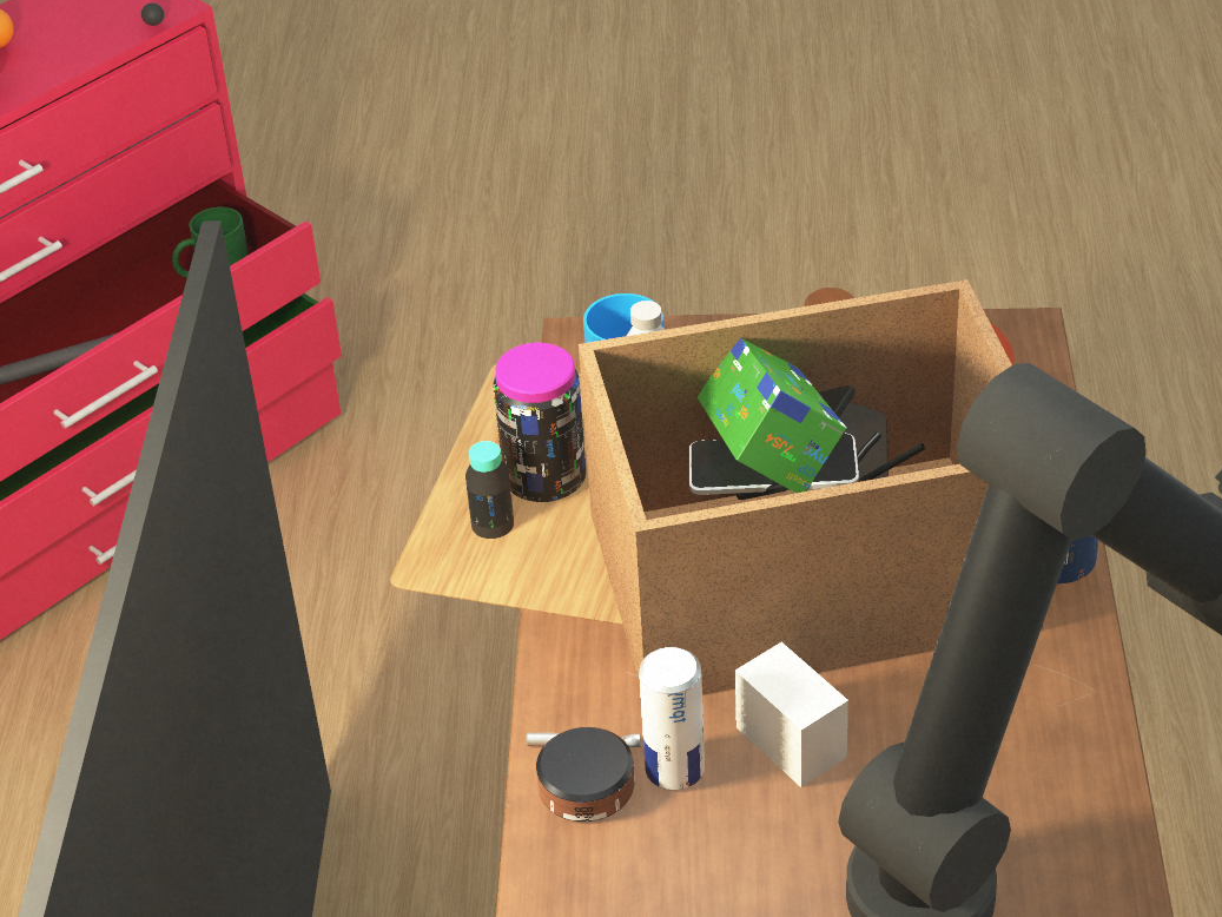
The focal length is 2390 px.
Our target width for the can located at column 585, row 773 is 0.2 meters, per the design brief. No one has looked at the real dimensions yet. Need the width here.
0.08 meters.

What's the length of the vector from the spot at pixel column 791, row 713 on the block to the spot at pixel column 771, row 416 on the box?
0.26 meters.

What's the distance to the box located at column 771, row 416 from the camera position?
2.08 meters.

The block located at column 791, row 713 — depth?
2.07 meters.

